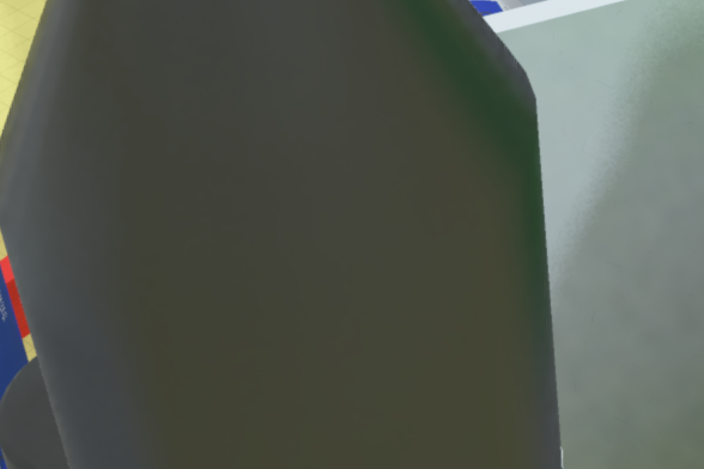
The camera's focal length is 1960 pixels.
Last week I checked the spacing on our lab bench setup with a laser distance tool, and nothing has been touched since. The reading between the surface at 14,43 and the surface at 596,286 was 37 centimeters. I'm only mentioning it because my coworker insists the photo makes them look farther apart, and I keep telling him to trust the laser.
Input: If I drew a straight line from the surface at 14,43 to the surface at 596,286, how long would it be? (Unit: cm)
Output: 37 centimeters.
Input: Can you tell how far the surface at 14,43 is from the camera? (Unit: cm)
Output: About 79.6 centimeters.
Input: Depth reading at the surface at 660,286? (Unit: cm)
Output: About 50.4 centimeters.
